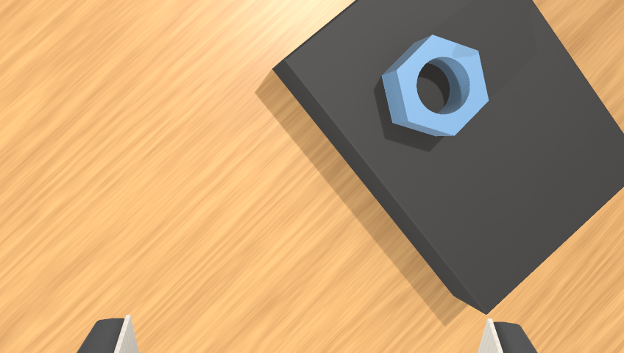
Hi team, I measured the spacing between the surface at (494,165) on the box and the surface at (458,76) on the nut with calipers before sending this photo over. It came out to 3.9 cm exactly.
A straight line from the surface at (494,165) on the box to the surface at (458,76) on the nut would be 3.9 cm long.
